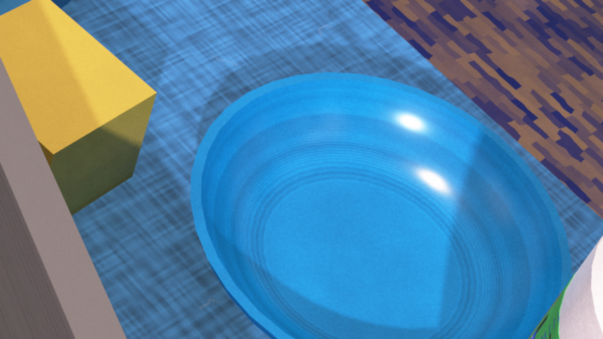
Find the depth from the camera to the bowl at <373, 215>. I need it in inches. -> Around 16.3 inches.
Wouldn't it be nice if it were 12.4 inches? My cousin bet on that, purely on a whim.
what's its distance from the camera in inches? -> 16.3 inches.
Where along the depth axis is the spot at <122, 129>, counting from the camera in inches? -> Roughly 14.7 inches from the viewpoint.
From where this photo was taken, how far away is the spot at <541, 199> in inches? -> Looks like 16.1 inches.
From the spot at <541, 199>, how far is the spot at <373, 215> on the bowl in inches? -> It comes to 2 inches.
